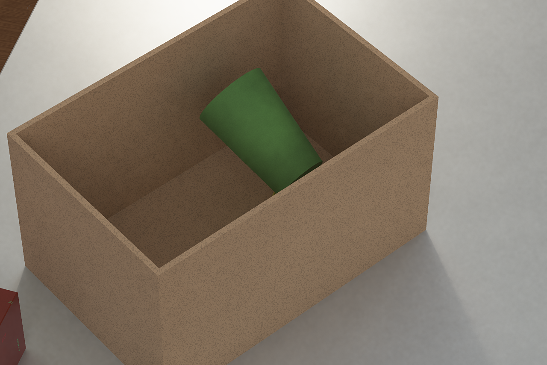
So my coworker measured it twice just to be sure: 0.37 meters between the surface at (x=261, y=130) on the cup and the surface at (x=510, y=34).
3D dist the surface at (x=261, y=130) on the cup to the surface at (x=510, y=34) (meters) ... 0.37
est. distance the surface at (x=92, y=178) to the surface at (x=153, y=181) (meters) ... 0.08
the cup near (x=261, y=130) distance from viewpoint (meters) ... 1.67
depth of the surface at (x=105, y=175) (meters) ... 1.72
